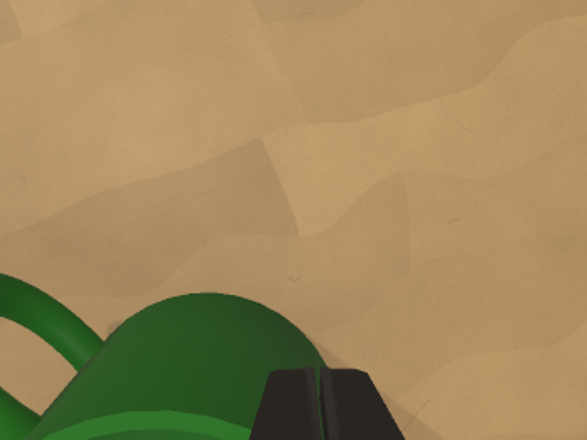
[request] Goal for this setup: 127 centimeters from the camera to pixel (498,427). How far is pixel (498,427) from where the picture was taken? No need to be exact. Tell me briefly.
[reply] Its depth is about 20 centimeters.
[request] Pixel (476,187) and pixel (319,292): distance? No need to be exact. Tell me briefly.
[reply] Around 5 centimeters.
